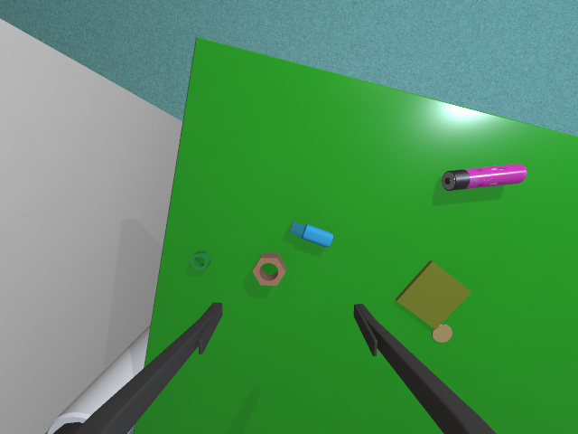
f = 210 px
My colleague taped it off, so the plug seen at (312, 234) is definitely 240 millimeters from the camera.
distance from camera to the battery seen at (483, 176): 221 millimeters
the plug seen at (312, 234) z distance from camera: 240 millimeters
